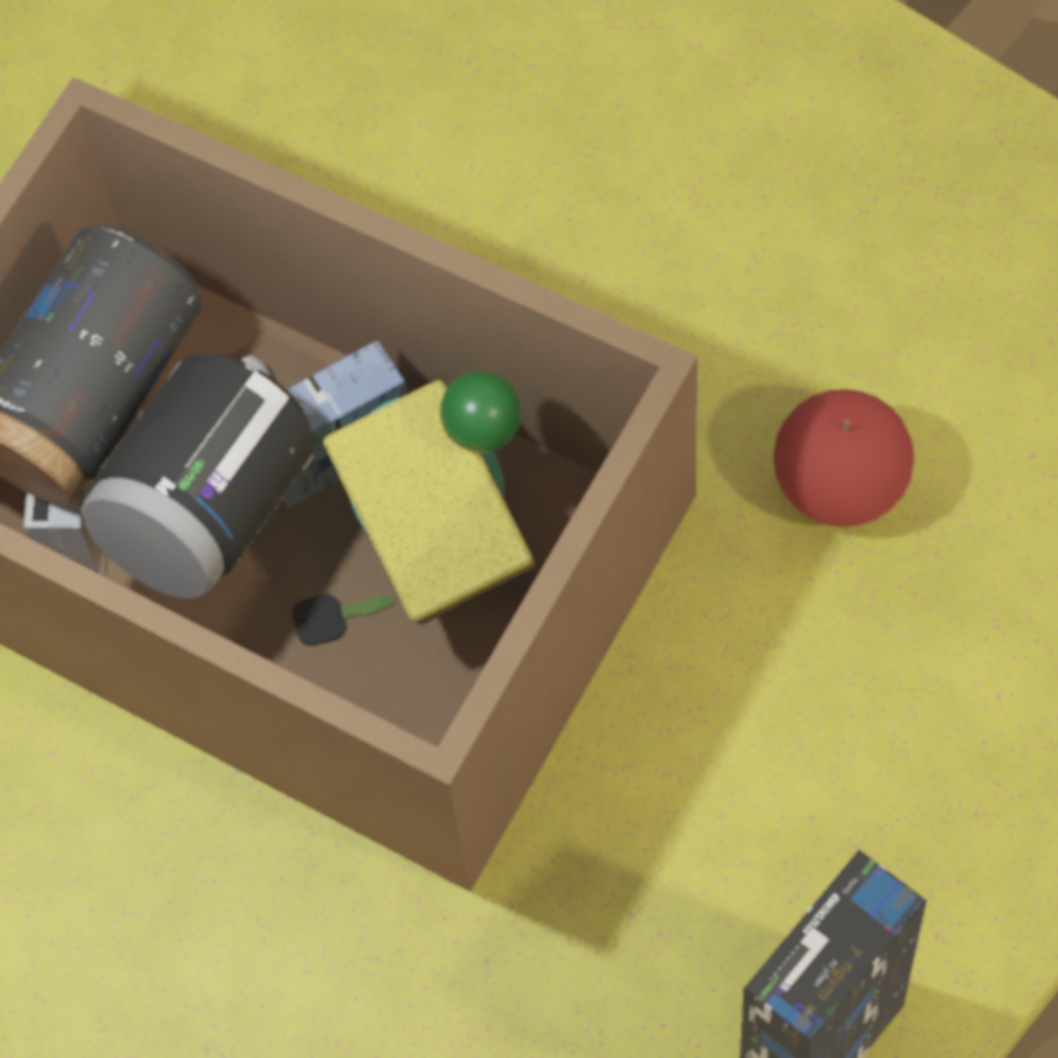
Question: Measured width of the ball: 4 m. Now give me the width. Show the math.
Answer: 4 m can't be right, so I'll go by the picture.
Distance ≈ 164.2 cm
Edges: (440, 411), (519, 411)
Apparent size = 519 − 440 = 79 px
Focal length ≈ 3170 px
Real size = distance × apparent size / focal length = 164.2 × 79 / 3170 = 4.1 cm
